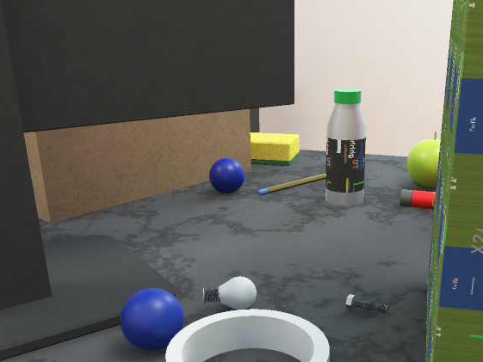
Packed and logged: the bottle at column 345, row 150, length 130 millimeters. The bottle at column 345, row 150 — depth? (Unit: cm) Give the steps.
Actual span = 13.0 cm (from the question)
Endpoints: (343, 205), (348, 89)
Apparent span = sqrt((348 - 343)^2 + (205 - 89)^2) = 116 px
Focal length: about 580 px
Distance = focal length * actual span / apparent span = 580 * 13.0 / 116 = 65.0 cm
